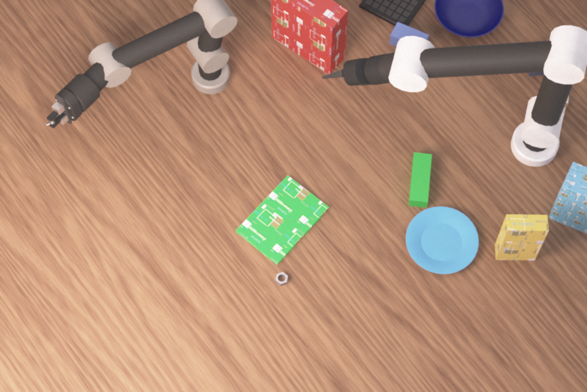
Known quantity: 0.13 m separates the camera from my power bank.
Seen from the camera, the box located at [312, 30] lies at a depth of 2.9 m.
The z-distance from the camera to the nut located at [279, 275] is 2.8 m.
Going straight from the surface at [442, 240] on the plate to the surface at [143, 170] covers 0.7 m.
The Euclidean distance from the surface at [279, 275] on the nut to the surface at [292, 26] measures 0.6 m.
